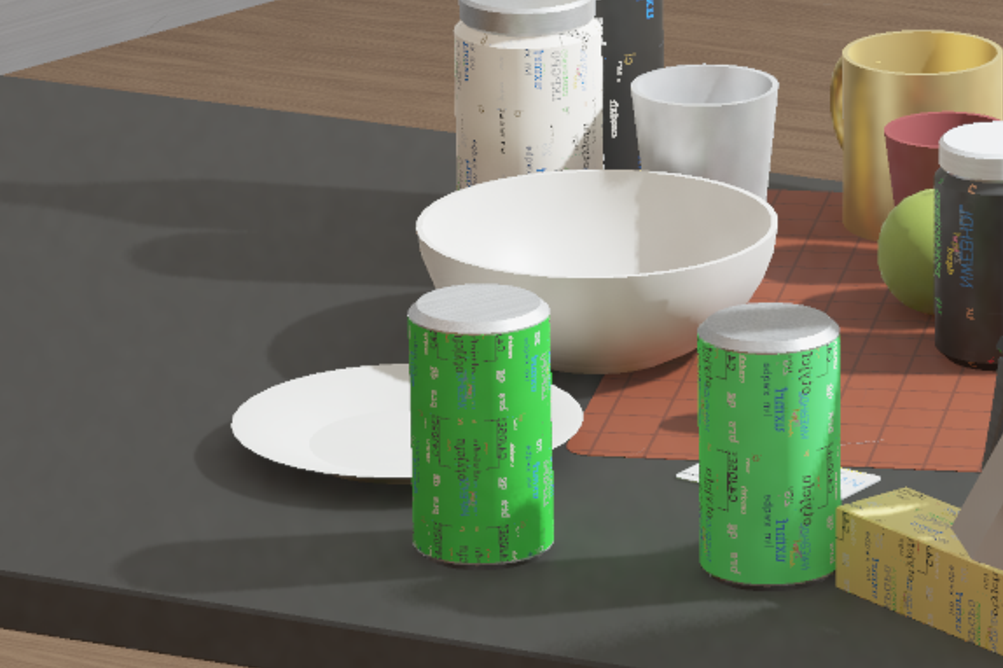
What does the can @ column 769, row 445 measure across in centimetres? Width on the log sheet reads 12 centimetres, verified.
Using the given value, 12 centimetres.
